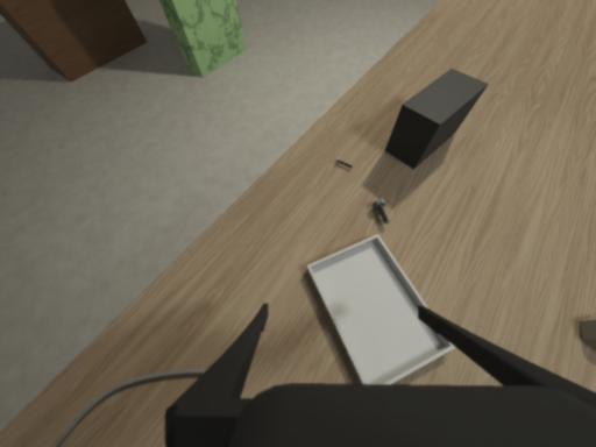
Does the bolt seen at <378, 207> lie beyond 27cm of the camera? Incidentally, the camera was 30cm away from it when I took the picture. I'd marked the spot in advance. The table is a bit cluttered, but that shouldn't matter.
yes
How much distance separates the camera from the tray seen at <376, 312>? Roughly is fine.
about 25cm
